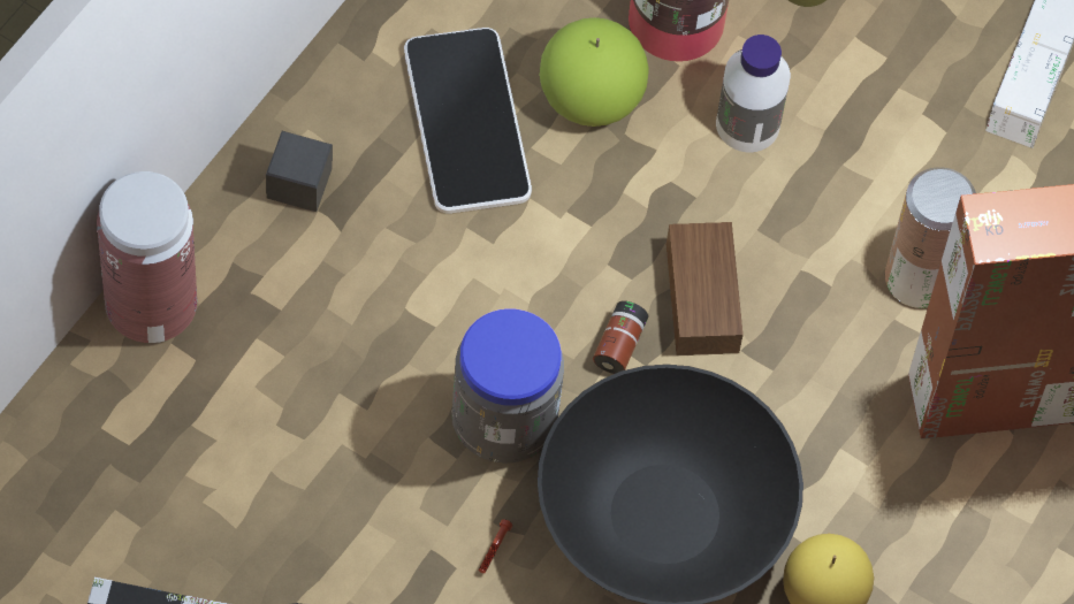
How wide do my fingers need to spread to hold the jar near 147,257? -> I'd say 0.2 feet.
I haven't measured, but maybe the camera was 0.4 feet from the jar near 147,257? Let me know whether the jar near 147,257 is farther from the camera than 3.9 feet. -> yes
